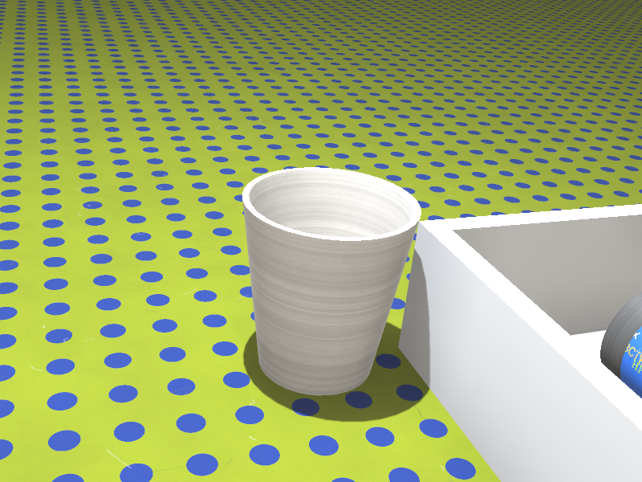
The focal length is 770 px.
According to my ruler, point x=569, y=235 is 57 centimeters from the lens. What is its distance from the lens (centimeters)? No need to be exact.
57 centimeters.
